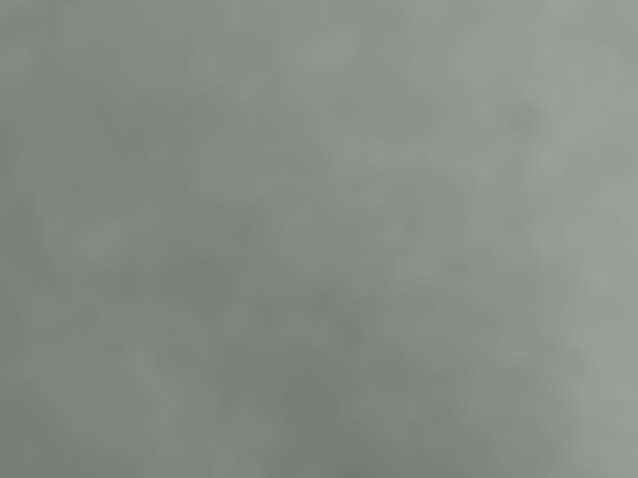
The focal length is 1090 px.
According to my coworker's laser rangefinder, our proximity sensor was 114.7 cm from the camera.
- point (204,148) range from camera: 11.1 cm.
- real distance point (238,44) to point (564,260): 3.8 cm.
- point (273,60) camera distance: 10.7 cm.
